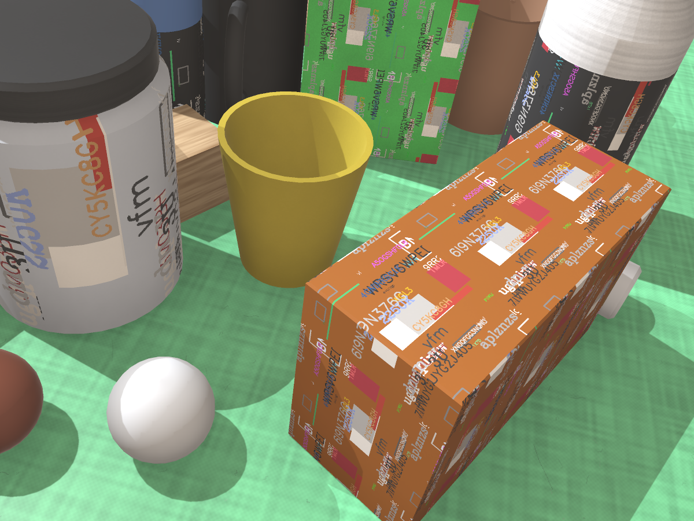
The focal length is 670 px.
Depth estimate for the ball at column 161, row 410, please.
23.6 cm
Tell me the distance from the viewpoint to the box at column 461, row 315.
20.9 cm
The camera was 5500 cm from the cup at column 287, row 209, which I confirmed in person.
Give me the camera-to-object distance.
That 5500 cm doesn't fit this picture. I'd estimate 28.7 cm.
